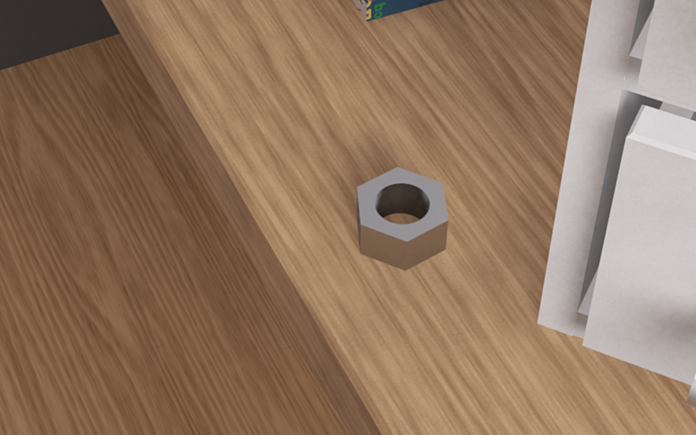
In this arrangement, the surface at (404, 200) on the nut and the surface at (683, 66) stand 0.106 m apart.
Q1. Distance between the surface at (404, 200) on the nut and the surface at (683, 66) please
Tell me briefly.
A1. It's 0.106 m, as stated.

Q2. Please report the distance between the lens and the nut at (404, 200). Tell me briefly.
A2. 0.34 m from the camera.

